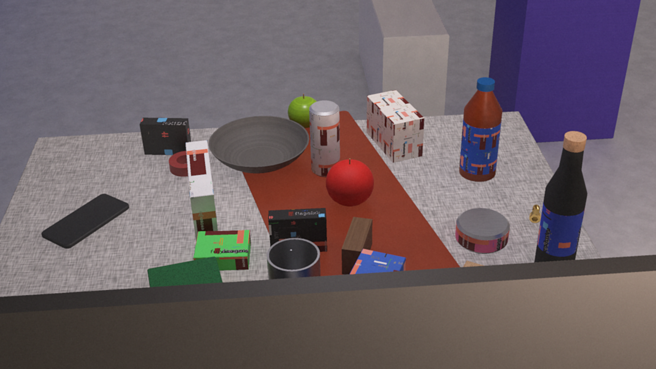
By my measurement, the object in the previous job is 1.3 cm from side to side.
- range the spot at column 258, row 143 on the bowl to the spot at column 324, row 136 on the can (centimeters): 19
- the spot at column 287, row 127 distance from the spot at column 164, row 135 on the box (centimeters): 23
